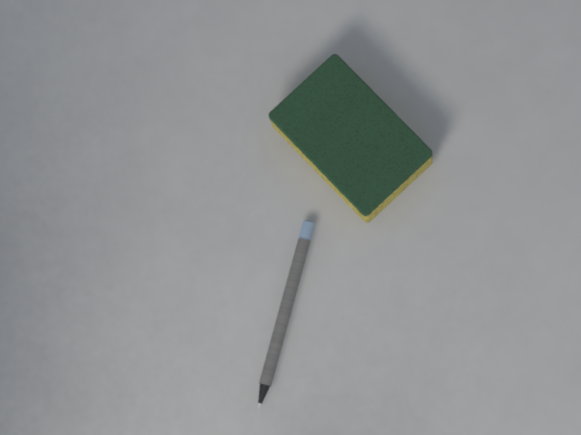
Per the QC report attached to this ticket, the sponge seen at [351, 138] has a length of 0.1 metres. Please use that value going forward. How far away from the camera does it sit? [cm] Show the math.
Real size ≈ 10.0 cm (as stated)
Edges: (300, 84), (402, 190)
Apparent size = √((402 − 300)² + (190 − 84)²) = 147 px
Focal length ≈ 1870 px
Depth = focal length × real size / apparent size = 1870 × 10.0 / 147 = 127.2 cm
